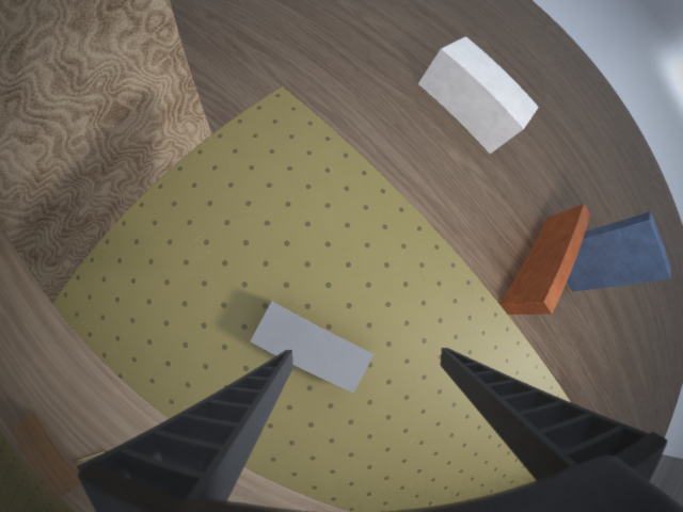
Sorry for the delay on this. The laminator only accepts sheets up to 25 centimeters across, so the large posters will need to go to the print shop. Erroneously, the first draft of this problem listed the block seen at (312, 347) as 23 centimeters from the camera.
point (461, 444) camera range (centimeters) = 24.3
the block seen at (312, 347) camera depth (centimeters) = 21.5
